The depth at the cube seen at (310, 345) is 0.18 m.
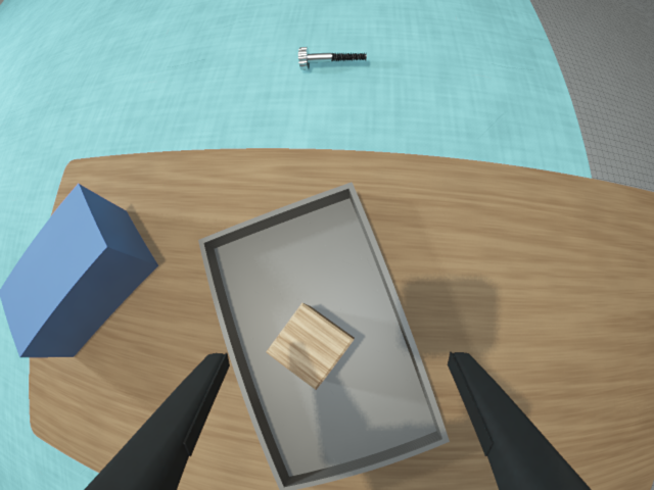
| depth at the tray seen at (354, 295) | 0.22 m. |
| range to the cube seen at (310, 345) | 0.18 m. |
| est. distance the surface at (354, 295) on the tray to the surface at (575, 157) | 0.23 m. |
